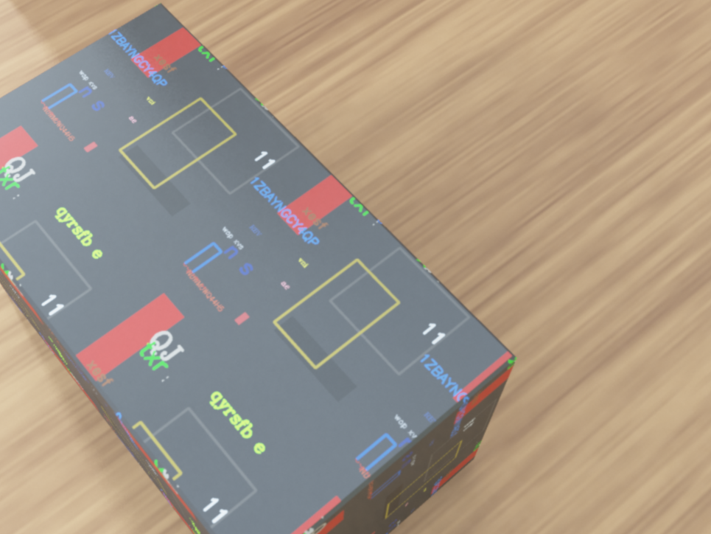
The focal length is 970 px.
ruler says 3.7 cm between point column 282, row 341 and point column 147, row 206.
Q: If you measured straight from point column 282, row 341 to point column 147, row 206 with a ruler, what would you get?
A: 3.7 cm
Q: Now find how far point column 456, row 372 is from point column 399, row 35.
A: approximately 14.1 cm
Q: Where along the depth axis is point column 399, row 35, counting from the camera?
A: approximately 27.7 cm
